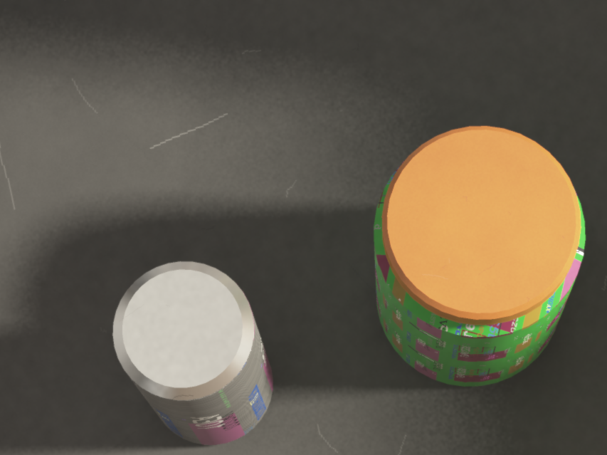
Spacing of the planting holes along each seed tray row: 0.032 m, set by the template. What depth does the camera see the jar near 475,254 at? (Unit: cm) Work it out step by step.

Real size ≈ 7.9 cm
Edges: (375, 260), (583, 251)
Apparent size = sqrt((583 - 375)^2 + (260 - 251)^2) = 208 px
Focal length ≈ 2120 px
Distance = focal length * real size / apparent size = 2120 * 7.9 / 208 = 80.5 cm
